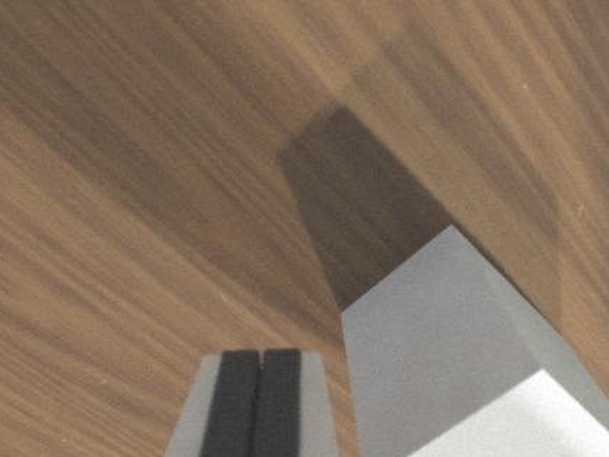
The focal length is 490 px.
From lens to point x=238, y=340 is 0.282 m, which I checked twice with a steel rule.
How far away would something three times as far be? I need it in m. 0.846 m.
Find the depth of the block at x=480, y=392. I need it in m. 0.17 m.
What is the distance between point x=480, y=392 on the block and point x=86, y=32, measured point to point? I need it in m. 0.208 m.
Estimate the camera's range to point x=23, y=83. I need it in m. 0.214 m.
